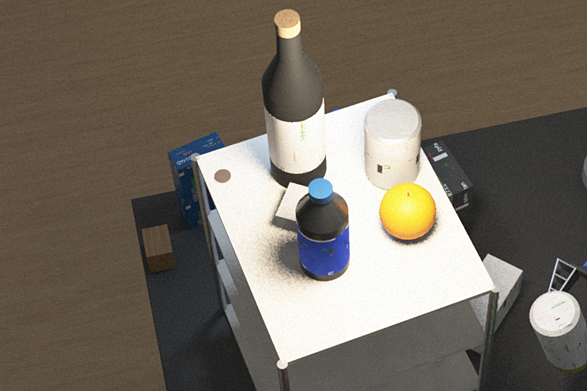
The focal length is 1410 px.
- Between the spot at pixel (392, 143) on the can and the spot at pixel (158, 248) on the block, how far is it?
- ~0.62 m
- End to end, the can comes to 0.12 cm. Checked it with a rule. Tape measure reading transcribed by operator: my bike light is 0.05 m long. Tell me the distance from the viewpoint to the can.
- ~1.8 m
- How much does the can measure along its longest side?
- It looks closer to 0.12 m, so I'd double-check that 0.12 cm.
